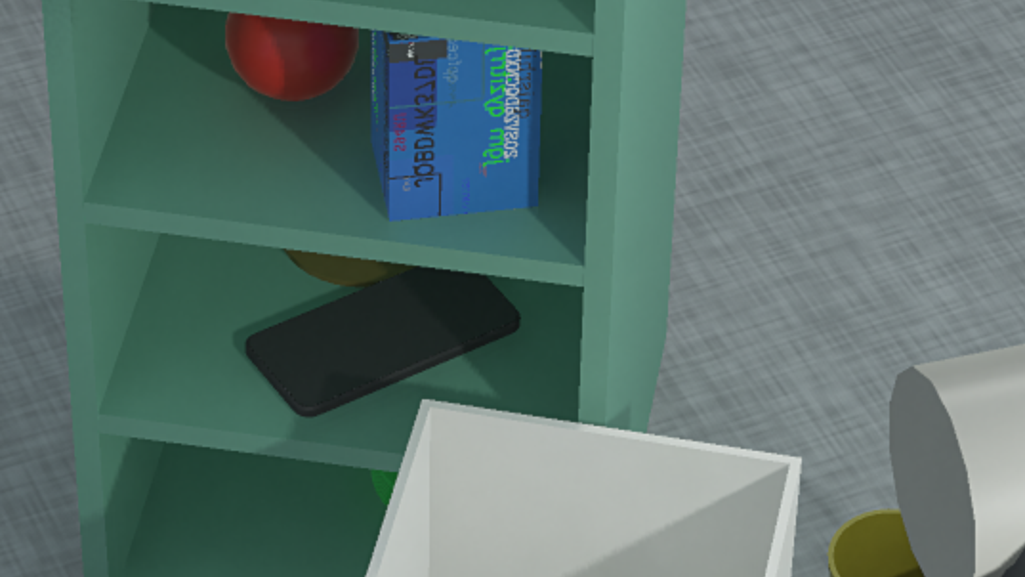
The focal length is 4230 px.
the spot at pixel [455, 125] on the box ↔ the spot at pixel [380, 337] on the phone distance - 0.22 m
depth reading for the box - 2.12 m
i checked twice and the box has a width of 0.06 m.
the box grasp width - 0.06 m
